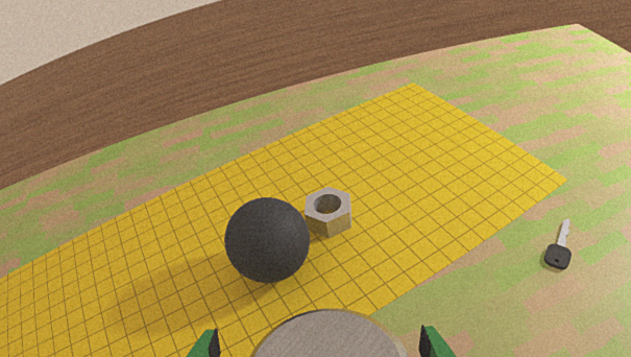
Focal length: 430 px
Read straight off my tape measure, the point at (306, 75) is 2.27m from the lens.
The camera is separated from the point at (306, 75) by 2.27m.
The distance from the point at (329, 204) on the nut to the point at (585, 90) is 0.34m.
